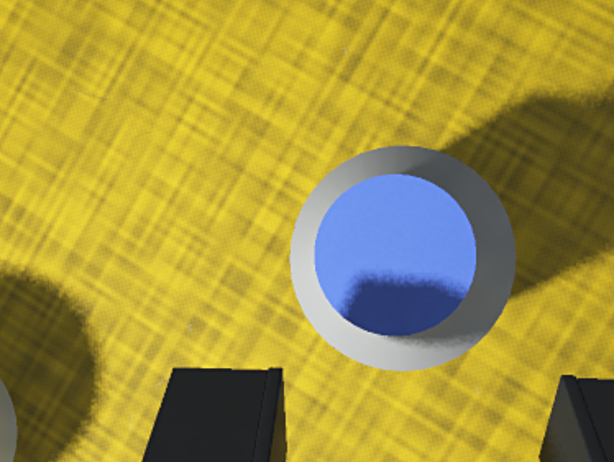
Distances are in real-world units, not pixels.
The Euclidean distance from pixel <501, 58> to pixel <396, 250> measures 13 cm.
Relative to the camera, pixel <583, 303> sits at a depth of 21.6 cm.
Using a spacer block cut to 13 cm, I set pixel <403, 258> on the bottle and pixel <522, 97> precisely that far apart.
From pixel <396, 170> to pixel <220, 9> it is 13.4 cm.
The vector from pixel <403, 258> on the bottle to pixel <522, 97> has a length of 13 cm.
